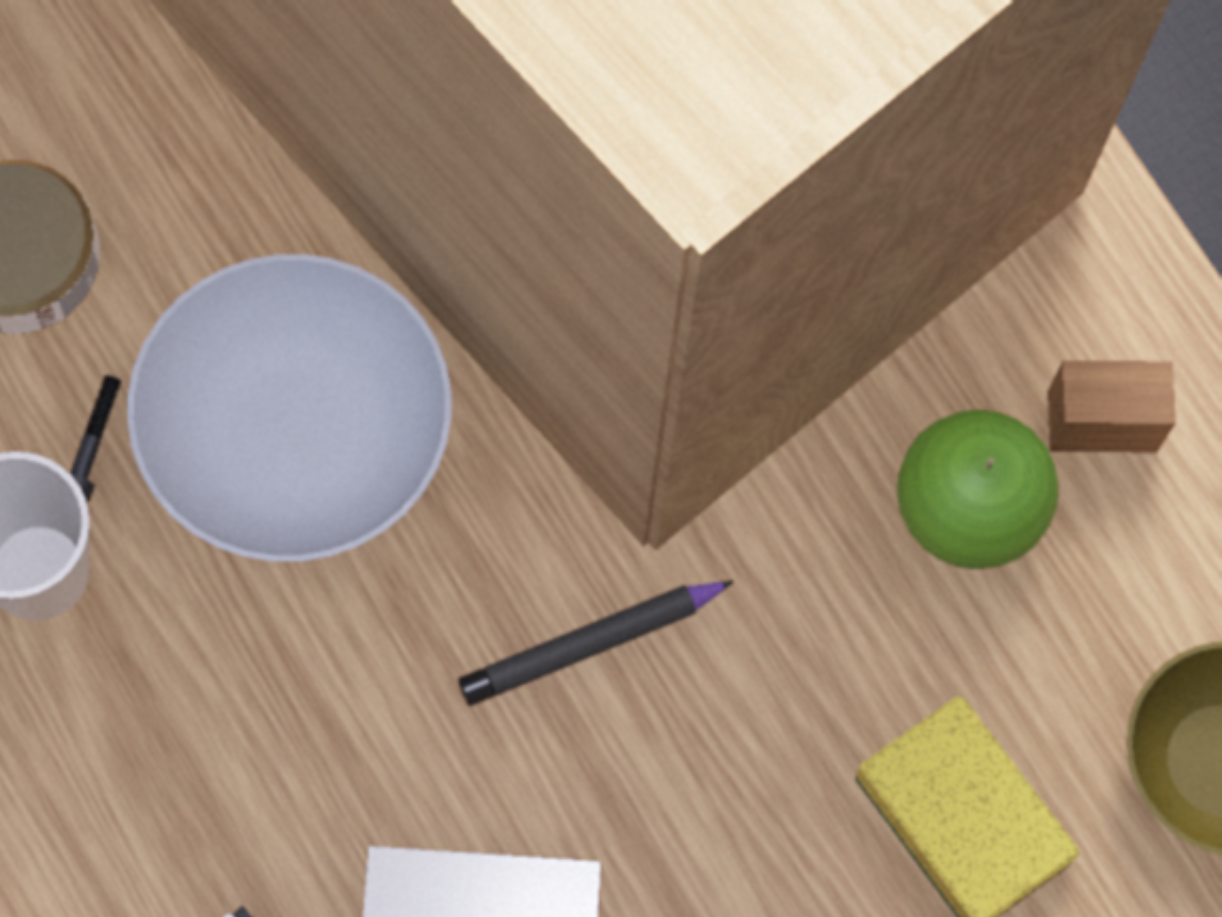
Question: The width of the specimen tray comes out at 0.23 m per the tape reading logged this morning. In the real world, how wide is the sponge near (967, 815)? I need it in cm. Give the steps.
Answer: Distance from the camera ≈ 153.7 cm
Edges: (910, 855), (1020, 773)
Apparent size = √((1020 − 910)² + (855 − 773)²) = 137 px
Focal length ≈ 3190 px
Real size = distance from the camera × apparent size ÷ focal length = 153.7 × 137 ÷ 3190 = 6.6 cm
